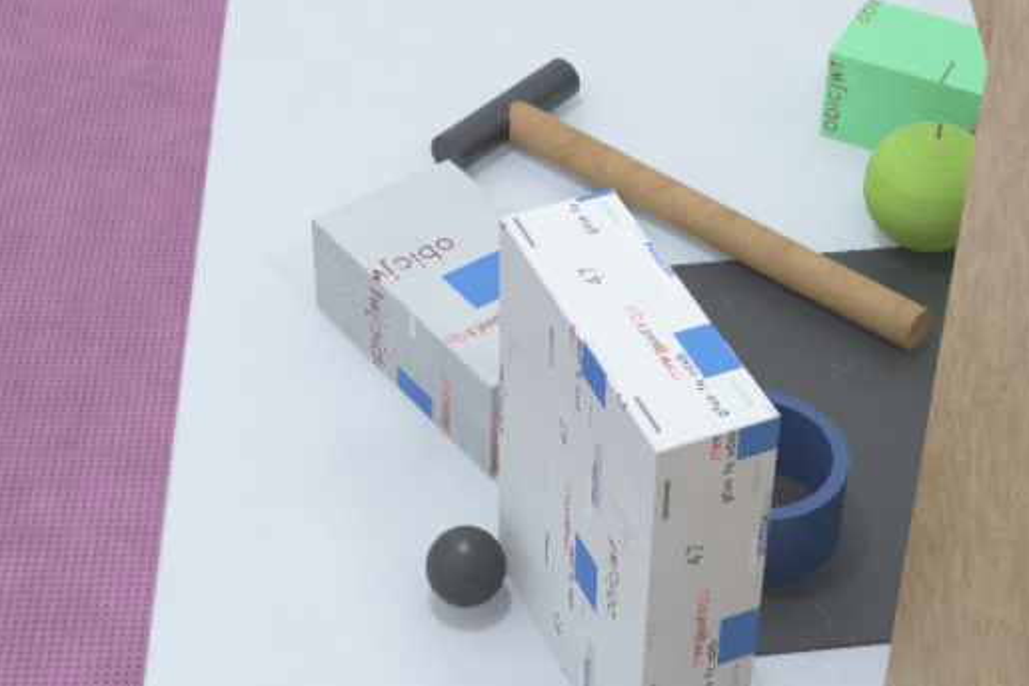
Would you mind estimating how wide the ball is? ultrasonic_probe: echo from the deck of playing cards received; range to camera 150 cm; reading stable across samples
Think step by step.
Distance ≈ 110.0 cm
Endpoints: (426, 567), (506, 567)
Span in the image = 506 - 426 = 80 px
Focal length ≈ 2290 px
Physical span = distance · span in the image / focal length = 110.0 · 80 / 2290 = 3.8 cm
